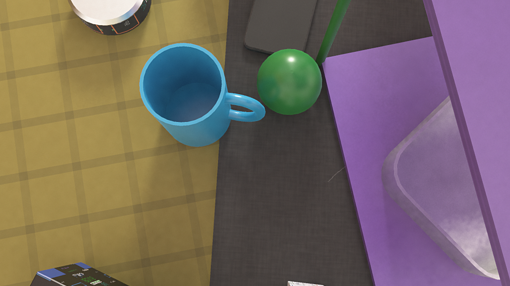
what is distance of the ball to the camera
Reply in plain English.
The camera depth at the ball is 44 cm.
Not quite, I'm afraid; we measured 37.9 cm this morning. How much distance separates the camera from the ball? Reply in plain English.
The depth of the ball is 37.9 cm.
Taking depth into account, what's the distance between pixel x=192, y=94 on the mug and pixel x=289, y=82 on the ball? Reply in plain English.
From pixel x=192, y=94 on the mug to pixel x=289, y=82 on the ball it is 10.2 cm.
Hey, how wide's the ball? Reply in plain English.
Edge to edge, the ball spans 5.5 cm.
